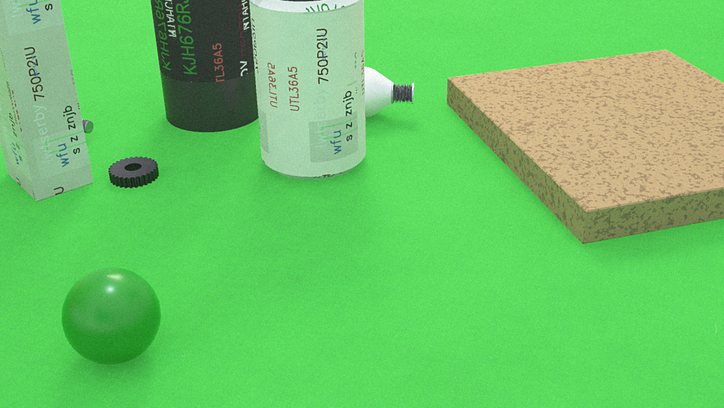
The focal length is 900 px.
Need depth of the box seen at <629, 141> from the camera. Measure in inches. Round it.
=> About 24 in.
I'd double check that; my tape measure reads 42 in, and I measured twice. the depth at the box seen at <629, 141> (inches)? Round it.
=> 42 in.
